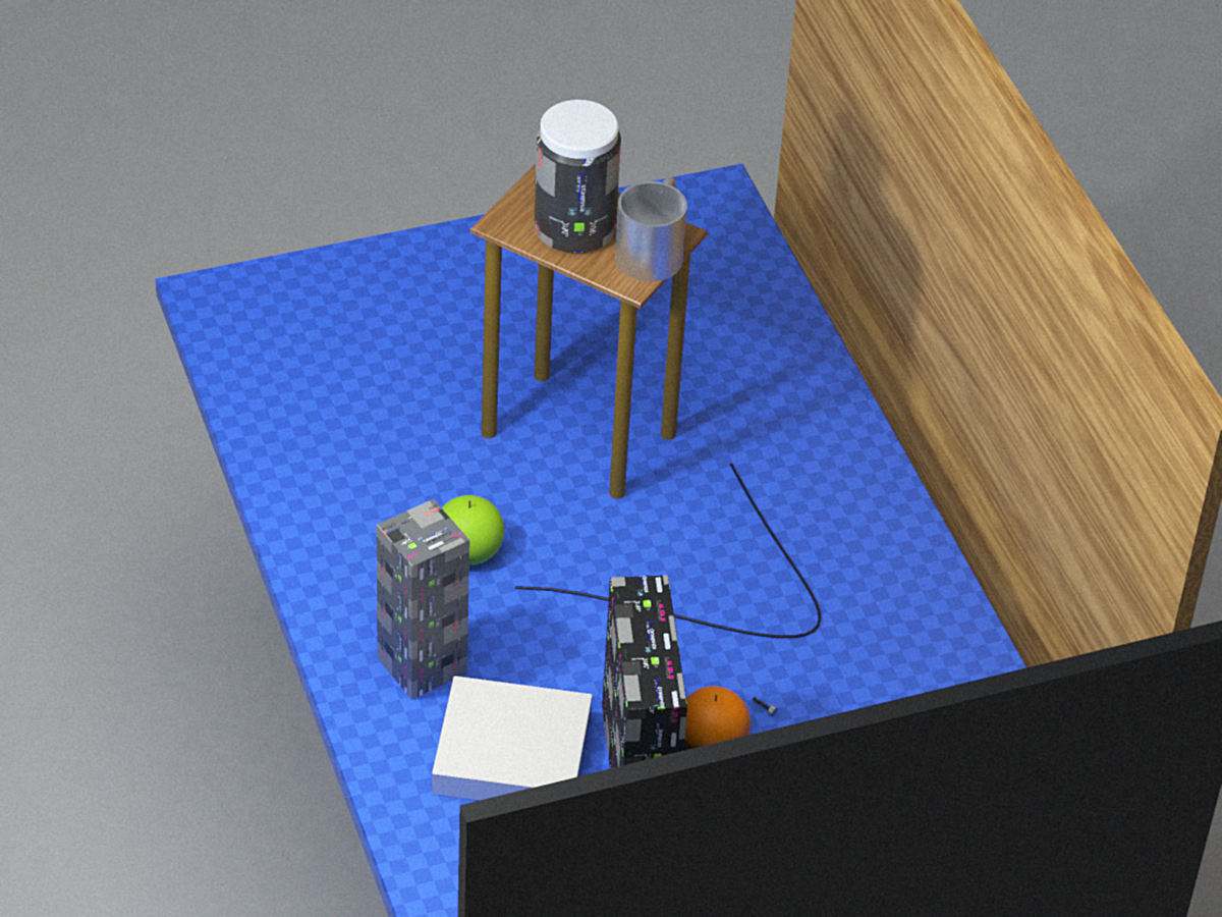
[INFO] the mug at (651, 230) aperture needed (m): 0.07
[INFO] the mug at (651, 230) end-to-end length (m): 0.11
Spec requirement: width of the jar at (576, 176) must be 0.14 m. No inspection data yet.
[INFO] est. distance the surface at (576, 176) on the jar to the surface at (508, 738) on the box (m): 0.59
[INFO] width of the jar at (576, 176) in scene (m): 0.09
